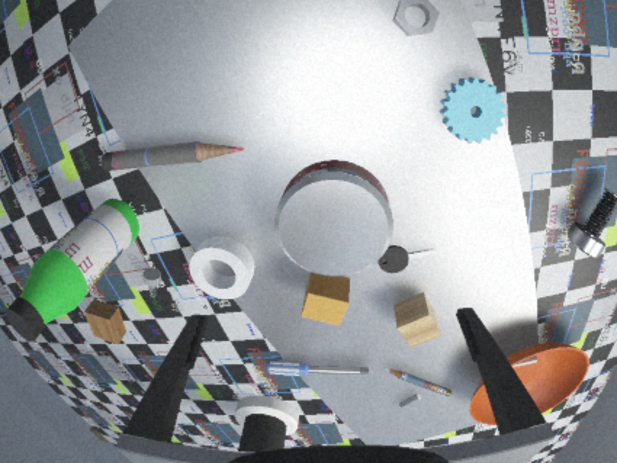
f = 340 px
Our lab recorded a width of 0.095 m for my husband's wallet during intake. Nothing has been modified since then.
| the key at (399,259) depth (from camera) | 0.278 m |
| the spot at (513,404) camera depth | 0.086 m |
